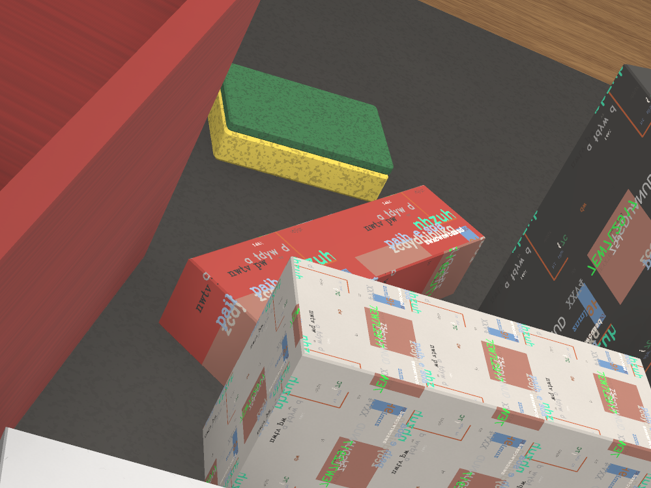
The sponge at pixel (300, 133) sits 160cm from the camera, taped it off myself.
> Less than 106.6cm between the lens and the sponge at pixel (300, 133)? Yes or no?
No
